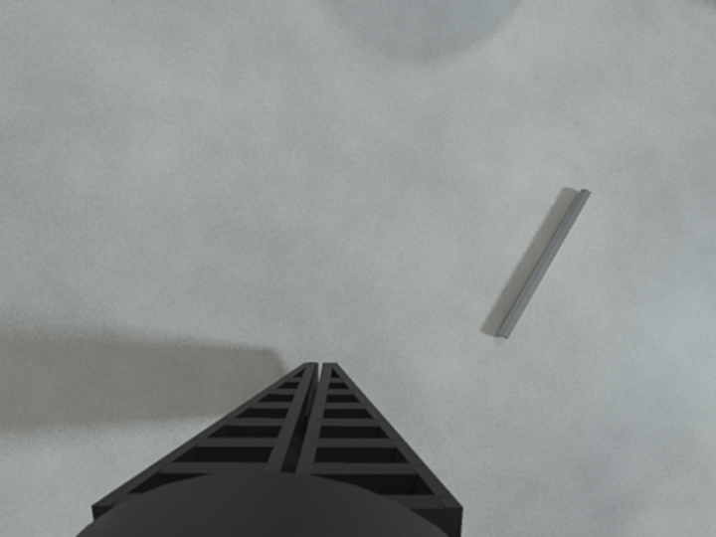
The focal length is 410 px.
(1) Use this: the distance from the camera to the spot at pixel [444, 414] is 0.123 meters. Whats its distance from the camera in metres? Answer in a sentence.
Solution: No need to estimate: it's 0.123 meters.
